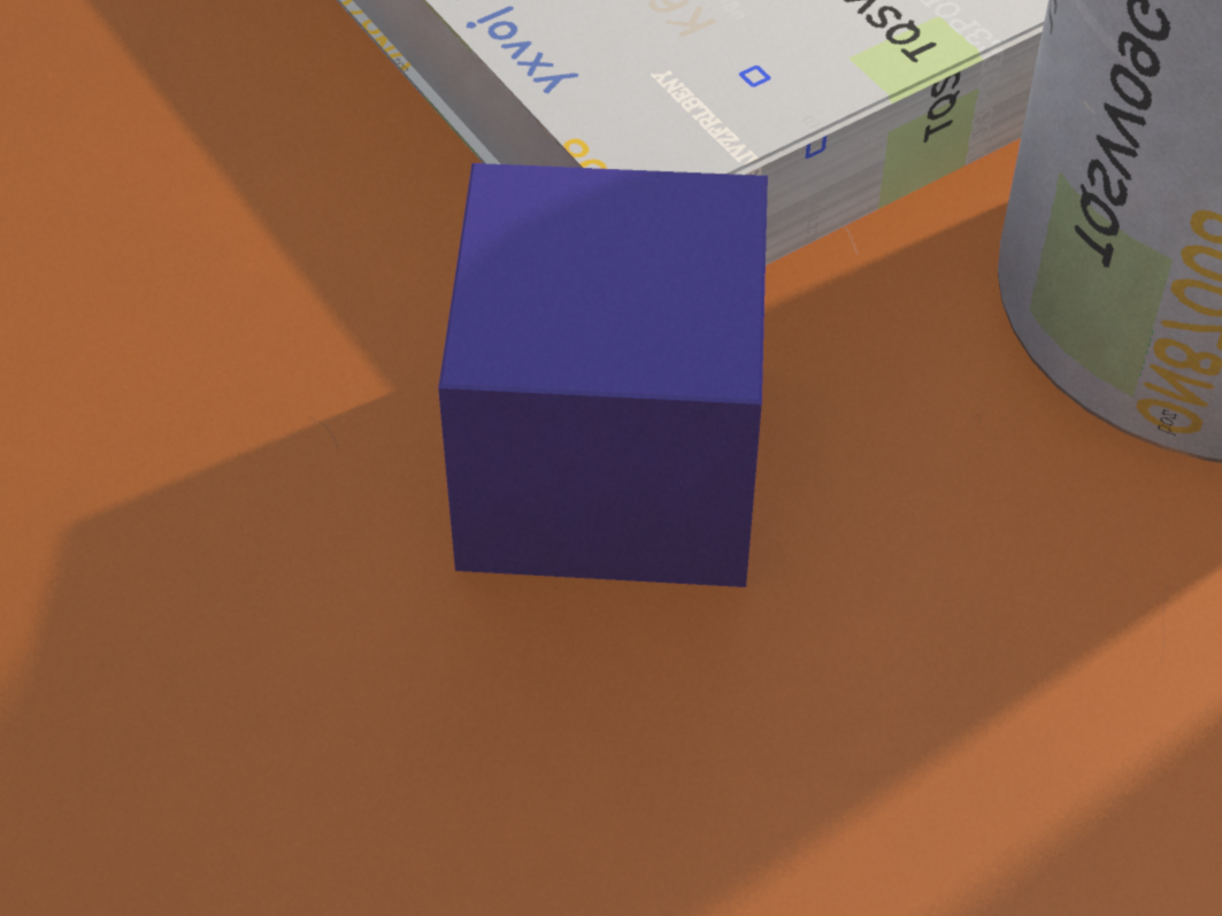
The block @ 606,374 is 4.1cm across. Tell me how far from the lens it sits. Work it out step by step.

True span ≈ 4.1 cm (from the question)
Edges: (441, 367), (762, 381)
Span in the image = √((762 − 441)² + (381 − 367)²) = 321 px
Focal length ≈ 2190 px
Depth = focal length × true span / span in the image = 2190 × 4.1 / 321 = 28.0 cm
